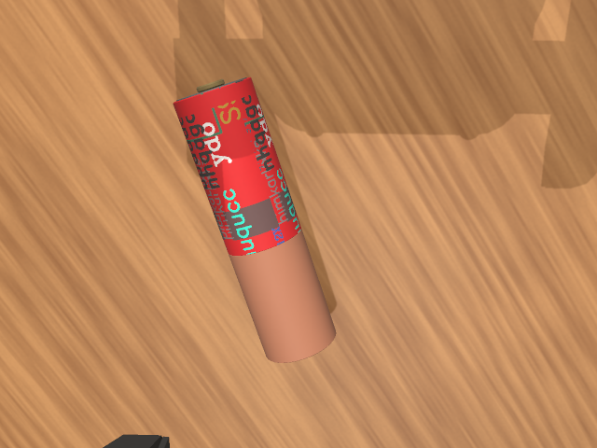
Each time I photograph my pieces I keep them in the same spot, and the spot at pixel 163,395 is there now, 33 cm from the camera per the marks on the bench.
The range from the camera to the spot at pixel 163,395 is 33 cm.
